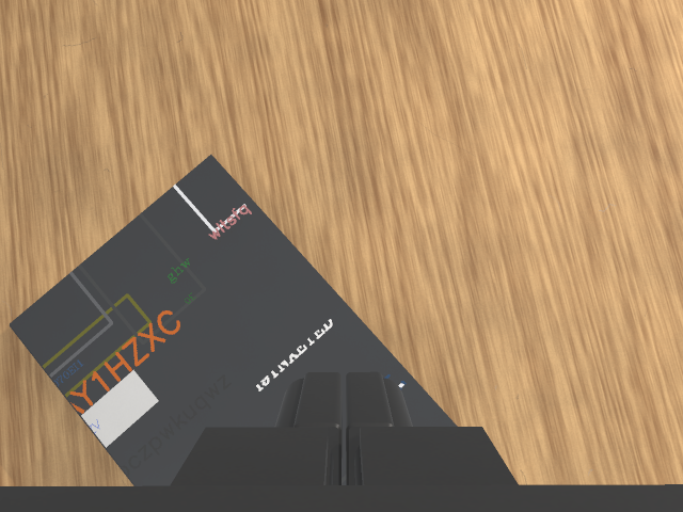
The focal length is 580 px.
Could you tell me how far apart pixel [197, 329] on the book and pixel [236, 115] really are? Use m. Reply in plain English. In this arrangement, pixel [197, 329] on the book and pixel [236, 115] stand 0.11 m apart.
The answer is 0.11 m.
